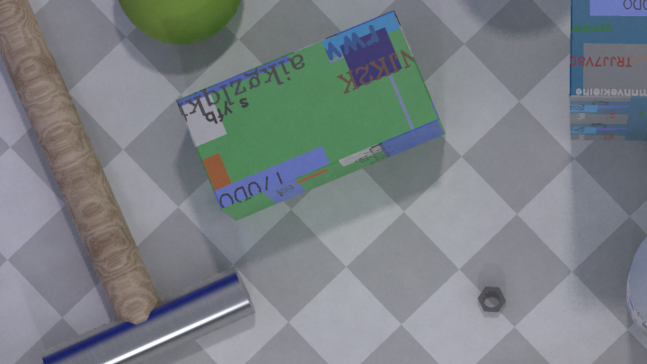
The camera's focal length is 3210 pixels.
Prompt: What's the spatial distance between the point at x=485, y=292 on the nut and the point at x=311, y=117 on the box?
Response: About 0.14 metres

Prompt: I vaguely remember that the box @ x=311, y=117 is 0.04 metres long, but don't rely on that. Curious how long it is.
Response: About 0.12 metres

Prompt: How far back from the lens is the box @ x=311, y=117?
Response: About 1.62 metres

